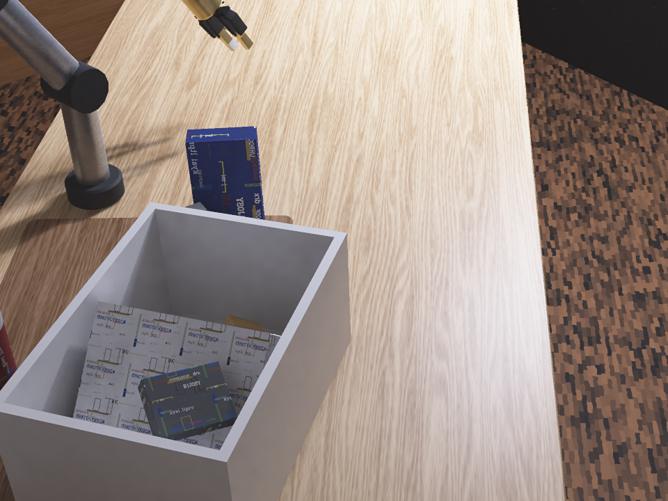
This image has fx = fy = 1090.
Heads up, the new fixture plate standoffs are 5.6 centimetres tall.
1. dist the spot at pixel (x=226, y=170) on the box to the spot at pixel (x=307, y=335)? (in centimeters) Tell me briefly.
roughly 36.9 cm
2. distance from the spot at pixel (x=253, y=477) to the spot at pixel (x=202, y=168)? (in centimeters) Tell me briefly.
Looks like 52.8 cm.
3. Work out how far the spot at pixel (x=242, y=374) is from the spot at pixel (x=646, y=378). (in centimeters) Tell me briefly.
Around 166.1 cm, point to point.
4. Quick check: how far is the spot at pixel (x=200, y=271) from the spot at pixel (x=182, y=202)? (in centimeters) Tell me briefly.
About 29.9 cm.
